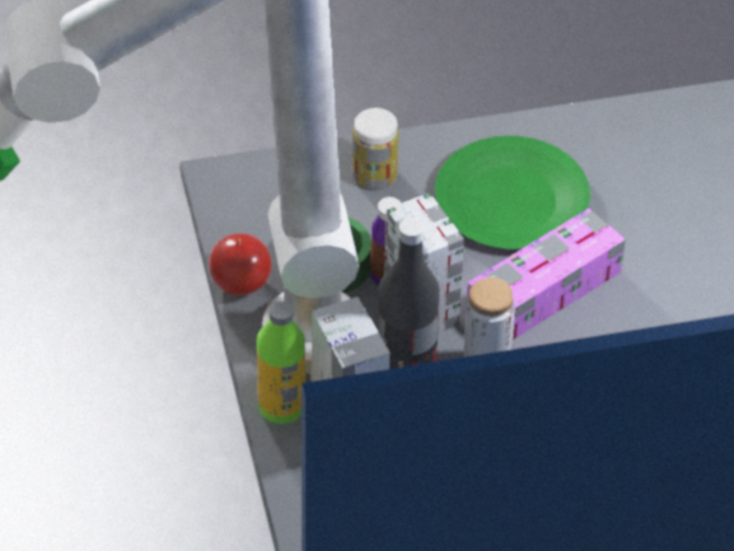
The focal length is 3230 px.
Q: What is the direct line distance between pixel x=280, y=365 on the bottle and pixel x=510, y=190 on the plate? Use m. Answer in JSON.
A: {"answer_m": 0.52}
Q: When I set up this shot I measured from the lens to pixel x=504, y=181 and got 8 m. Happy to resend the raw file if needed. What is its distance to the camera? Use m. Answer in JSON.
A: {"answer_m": 8}
